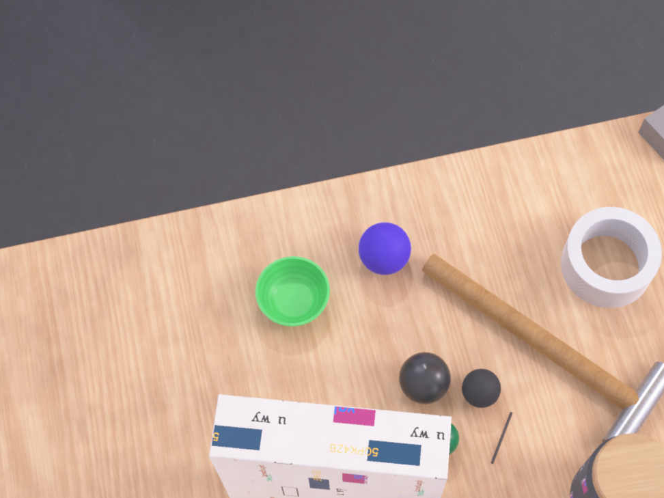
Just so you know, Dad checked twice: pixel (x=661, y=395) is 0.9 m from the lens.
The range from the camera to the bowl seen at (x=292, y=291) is 0.953 m.
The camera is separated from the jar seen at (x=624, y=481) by 0.798 m.
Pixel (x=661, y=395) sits 0.9 m from the camera.
